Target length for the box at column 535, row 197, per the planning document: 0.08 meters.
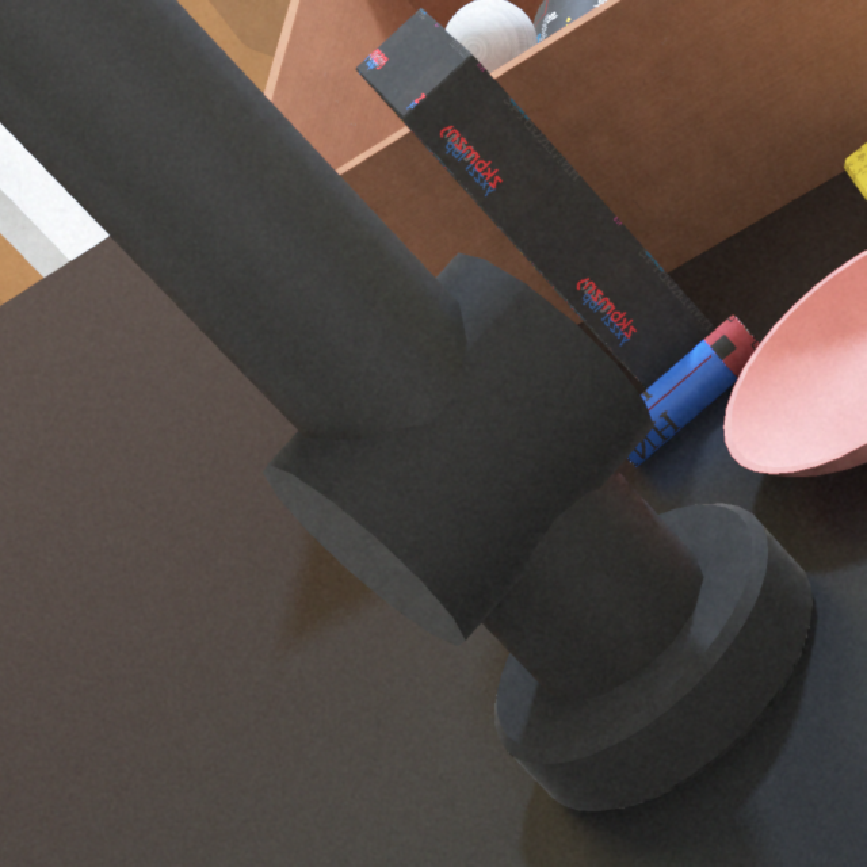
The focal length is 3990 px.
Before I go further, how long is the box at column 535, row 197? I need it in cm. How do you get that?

Depth: about 162.4 cm
Opposite edges: (390, 35), (681, 358)
Apparent size = sqrt((681 - 390)^2 + (358 - 35)^2) = 435 px
Physical size = depth * apparent size / focal length = 162.4 * 435 / 3990 = 17.7 cm
